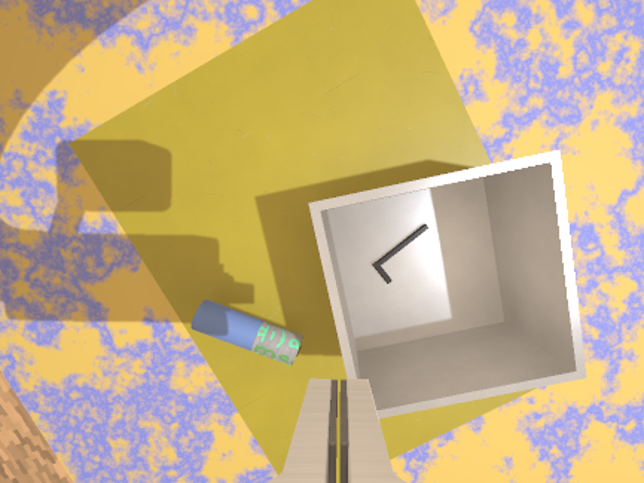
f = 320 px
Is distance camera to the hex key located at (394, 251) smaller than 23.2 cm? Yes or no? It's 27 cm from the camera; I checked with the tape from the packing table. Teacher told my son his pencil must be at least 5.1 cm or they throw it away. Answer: No
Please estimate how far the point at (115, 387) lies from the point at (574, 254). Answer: 44.2 cm
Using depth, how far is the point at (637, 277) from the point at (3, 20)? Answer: 58.4 cm
